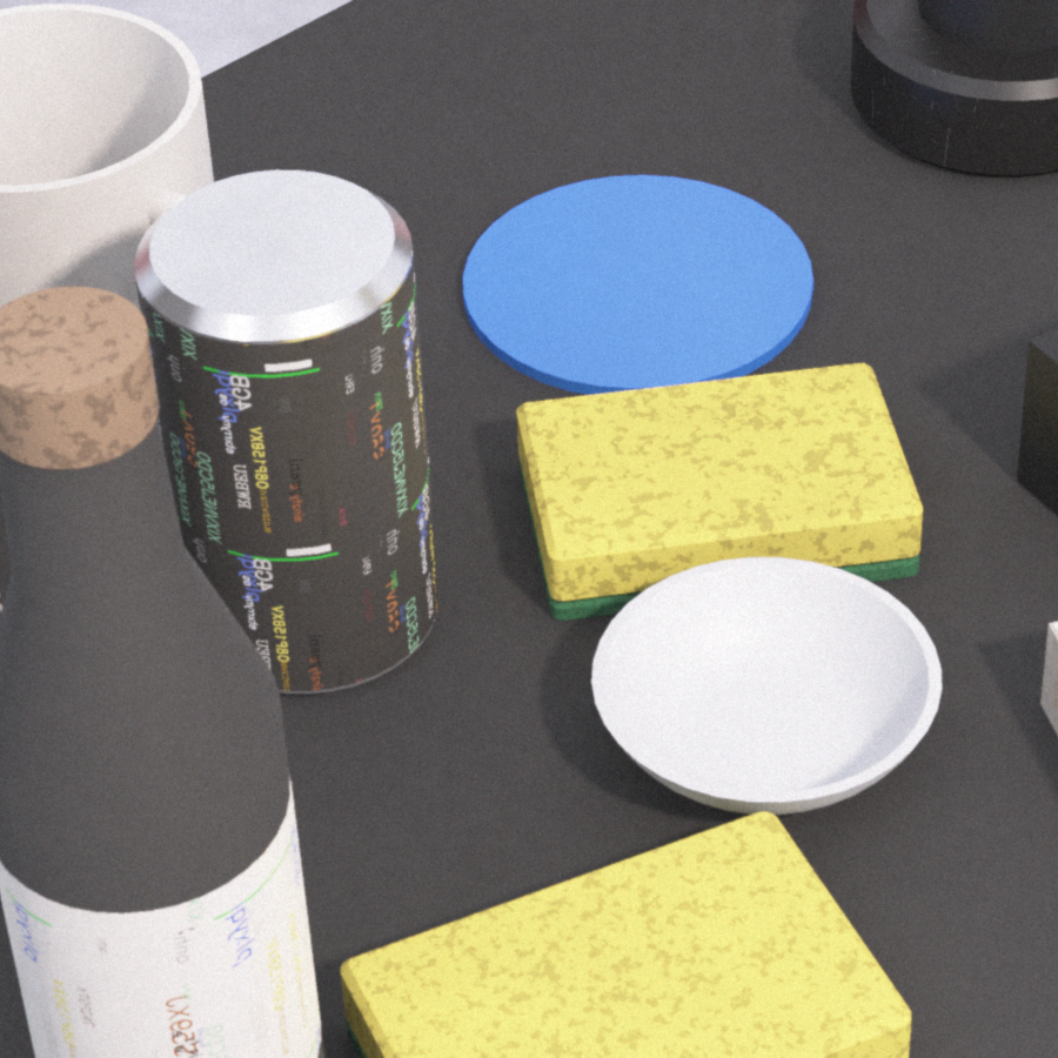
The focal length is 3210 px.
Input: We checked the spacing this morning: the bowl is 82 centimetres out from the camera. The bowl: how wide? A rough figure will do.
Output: approximately 9 centimetres
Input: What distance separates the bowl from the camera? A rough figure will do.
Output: 82 centimetres
